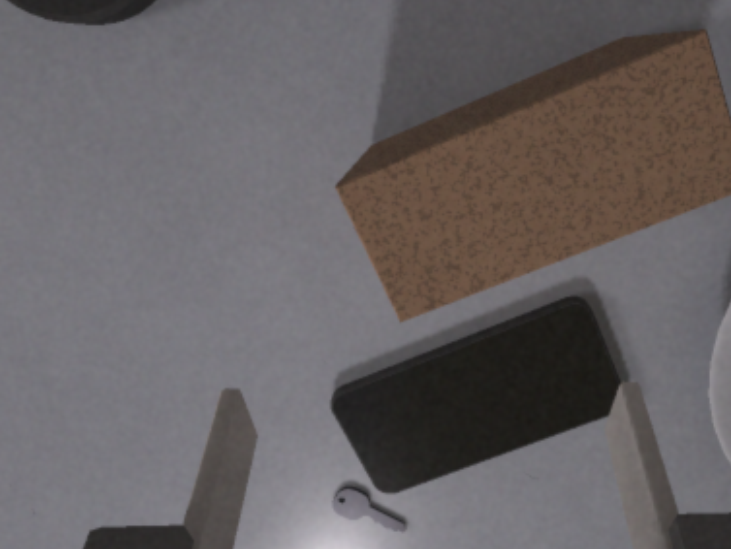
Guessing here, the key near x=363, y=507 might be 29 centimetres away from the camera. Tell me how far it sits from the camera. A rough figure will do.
36 centimetres
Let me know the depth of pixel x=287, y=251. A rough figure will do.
32 centimetres
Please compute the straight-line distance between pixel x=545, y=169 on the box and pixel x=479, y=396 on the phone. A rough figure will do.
17 centimetres
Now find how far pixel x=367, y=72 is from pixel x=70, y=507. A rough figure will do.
31 centimetres
